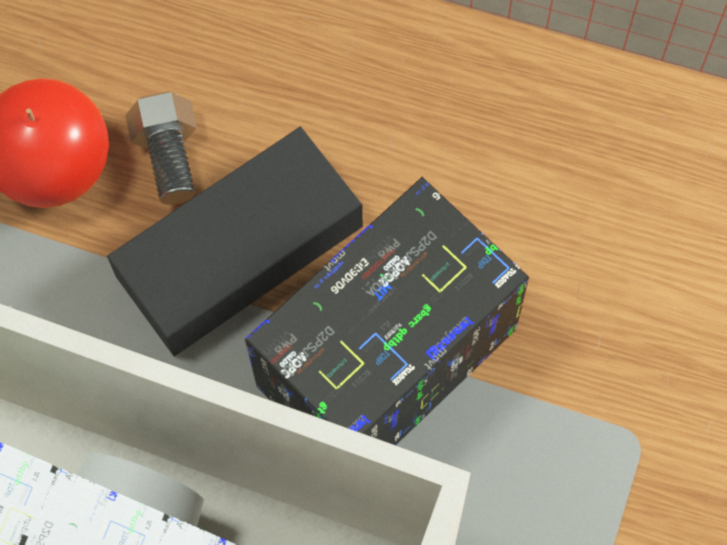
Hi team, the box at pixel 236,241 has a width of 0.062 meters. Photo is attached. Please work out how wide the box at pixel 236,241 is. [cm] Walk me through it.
Actual span ≈ 6.2 cm (from the question)
No estimate is needed, so the answer is 6.2 cm.
